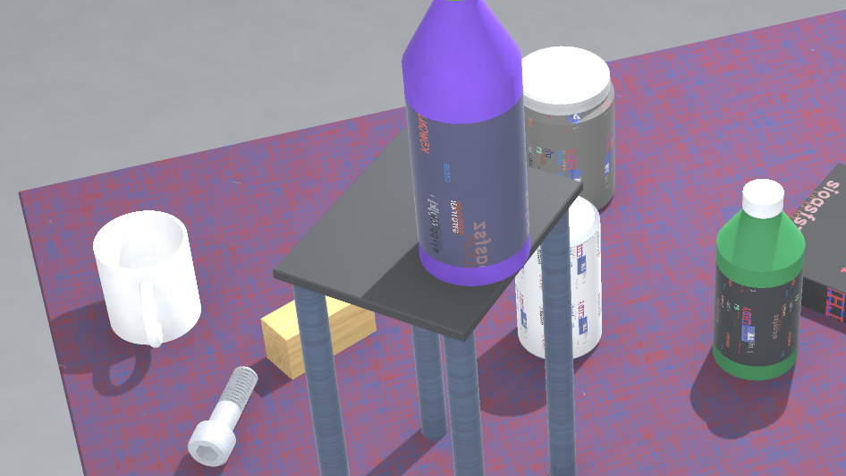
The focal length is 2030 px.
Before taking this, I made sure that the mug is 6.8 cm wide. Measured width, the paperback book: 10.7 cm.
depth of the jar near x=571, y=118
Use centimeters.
159.9 cm
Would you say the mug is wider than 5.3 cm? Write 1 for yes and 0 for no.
1
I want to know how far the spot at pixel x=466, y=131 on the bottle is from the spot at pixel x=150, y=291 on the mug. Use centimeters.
46.4 cm
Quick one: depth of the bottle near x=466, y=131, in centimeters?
113.6 cm
